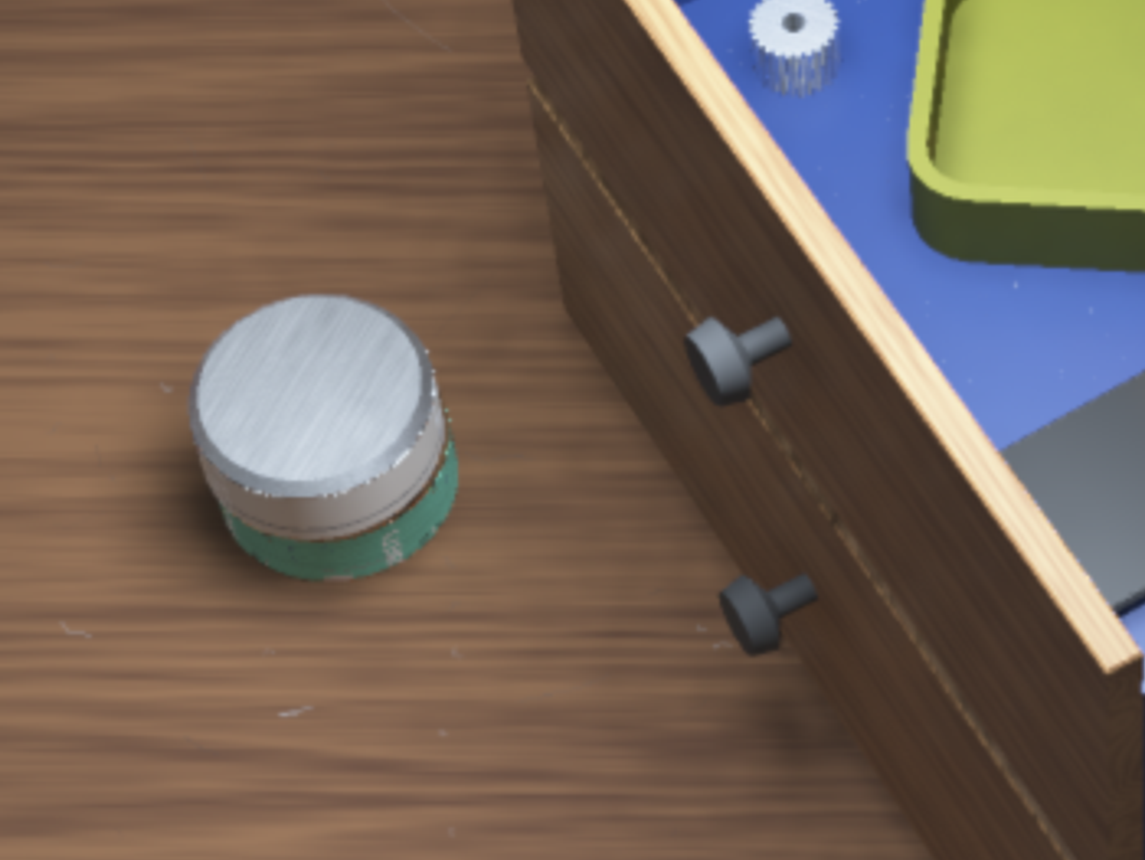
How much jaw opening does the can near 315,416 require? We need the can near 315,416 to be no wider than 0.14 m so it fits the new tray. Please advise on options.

It's about 0.08 m across.

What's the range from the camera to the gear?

That's 1.55 m.

